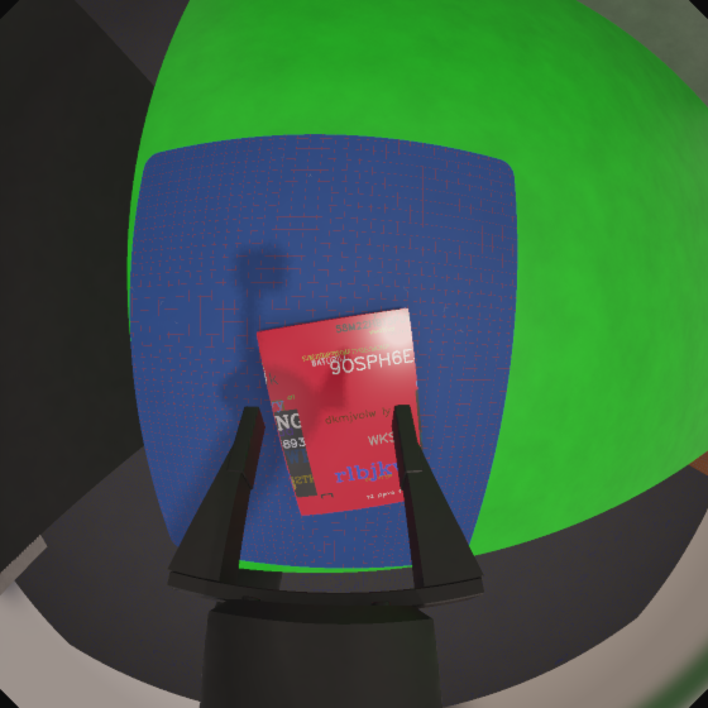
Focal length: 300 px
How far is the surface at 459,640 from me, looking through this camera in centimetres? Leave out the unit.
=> 131.2
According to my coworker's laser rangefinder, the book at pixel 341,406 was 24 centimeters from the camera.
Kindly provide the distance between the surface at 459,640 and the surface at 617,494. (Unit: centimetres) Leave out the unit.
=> 199.9
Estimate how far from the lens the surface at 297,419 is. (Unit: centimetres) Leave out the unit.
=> 24
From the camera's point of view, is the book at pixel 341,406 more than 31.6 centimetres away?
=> Nope
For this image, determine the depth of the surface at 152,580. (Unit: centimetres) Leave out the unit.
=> 110
